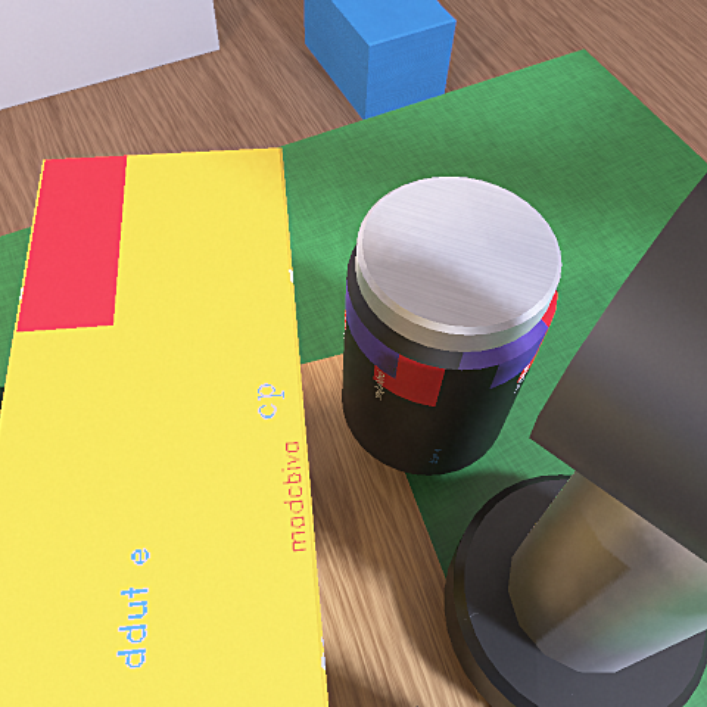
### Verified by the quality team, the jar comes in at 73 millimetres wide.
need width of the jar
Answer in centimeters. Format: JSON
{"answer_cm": 7.3}

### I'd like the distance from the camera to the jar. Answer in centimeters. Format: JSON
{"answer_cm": 24.1}

